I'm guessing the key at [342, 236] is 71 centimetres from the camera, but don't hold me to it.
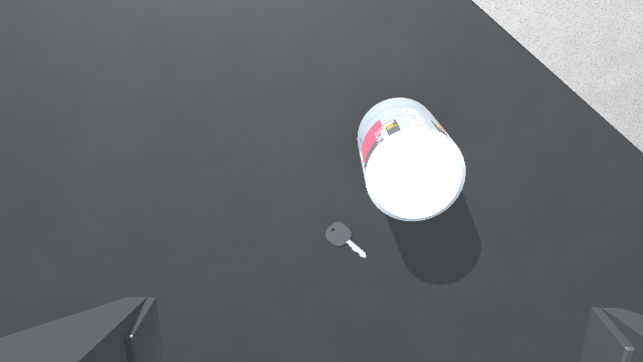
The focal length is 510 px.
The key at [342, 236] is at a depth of 50.7 centimetres.
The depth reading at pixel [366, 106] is 46.2 centimetres.
